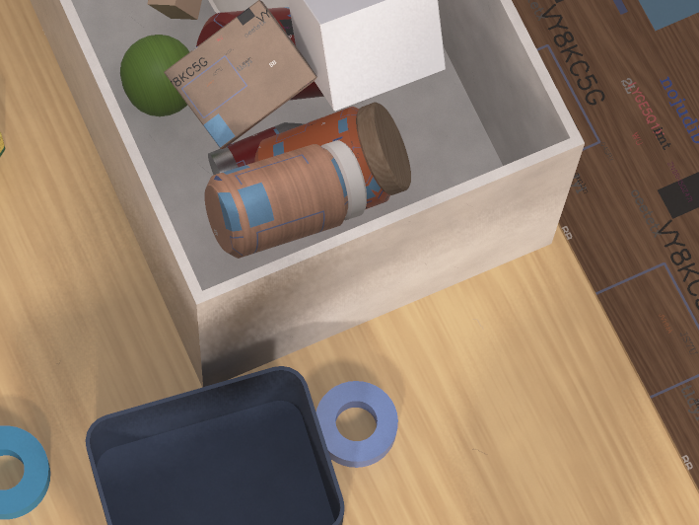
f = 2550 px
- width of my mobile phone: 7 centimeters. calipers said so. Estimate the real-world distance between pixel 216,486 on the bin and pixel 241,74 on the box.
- Around 32 centimeters.
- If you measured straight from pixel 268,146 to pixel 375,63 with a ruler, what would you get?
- Around 13 centimeters.
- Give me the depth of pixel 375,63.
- Around 185 centimeters.
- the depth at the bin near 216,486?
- Around 195 centimeters.
